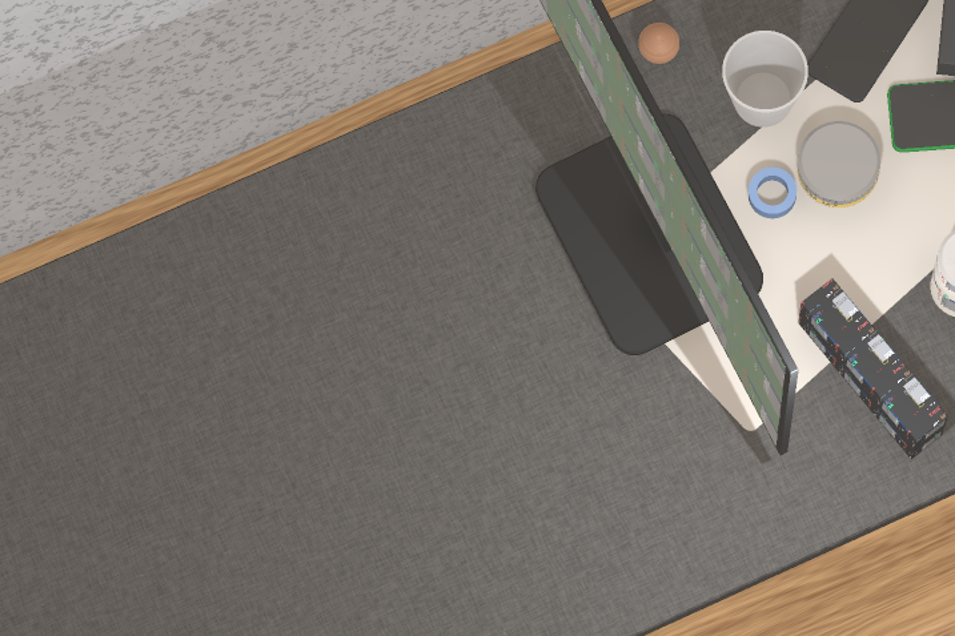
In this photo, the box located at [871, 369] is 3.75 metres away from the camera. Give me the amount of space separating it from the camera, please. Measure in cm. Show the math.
Distance from the camera: about 375.0 cm (your figure)
So the depth is 375.0 cm.
